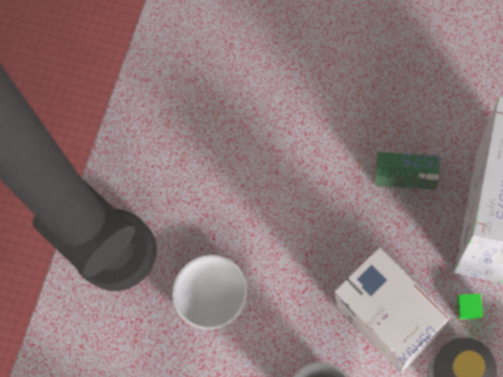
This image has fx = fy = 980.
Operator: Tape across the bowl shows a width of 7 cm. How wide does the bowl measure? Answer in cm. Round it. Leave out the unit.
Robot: 7
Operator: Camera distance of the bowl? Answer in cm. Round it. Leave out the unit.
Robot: 96
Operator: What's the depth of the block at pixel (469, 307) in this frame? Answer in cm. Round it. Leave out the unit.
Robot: 94
